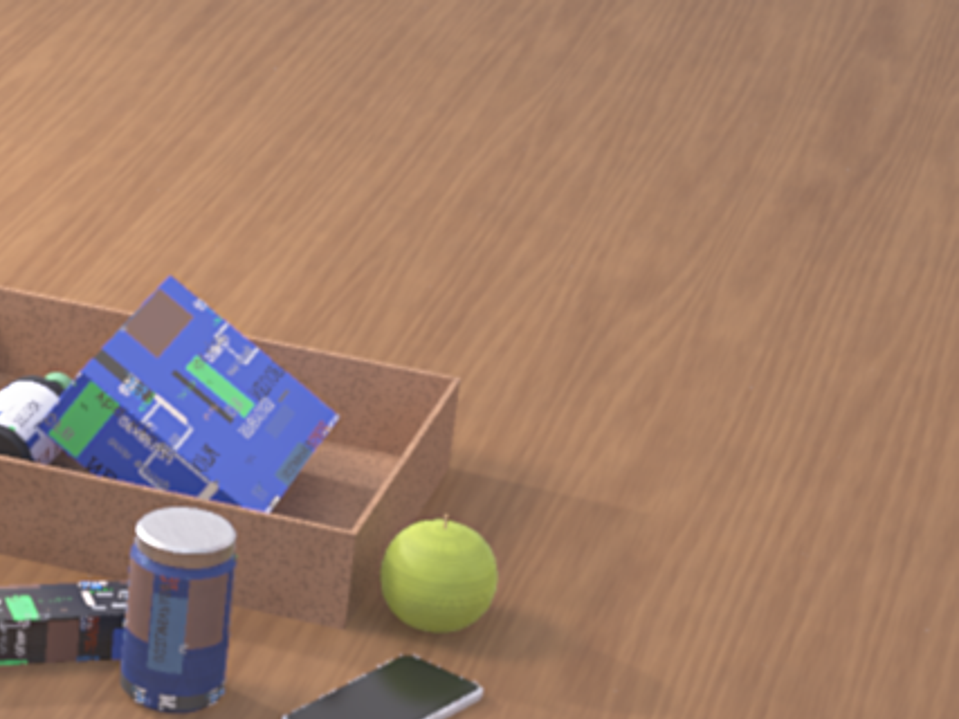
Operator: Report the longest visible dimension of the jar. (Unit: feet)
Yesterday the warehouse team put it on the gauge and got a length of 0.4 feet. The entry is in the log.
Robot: 0.4
